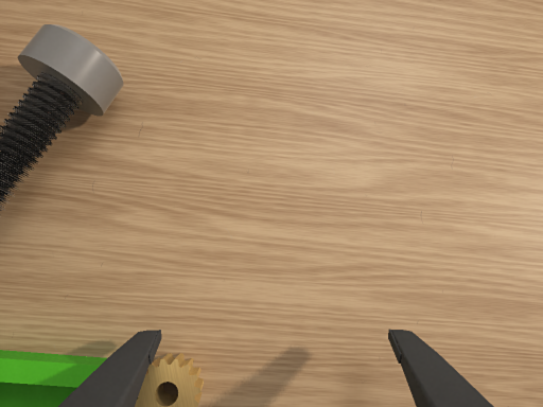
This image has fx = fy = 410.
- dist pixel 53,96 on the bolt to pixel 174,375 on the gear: 11.9 centimeters
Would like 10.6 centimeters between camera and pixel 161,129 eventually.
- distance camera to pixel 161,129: 19.4 centimeters
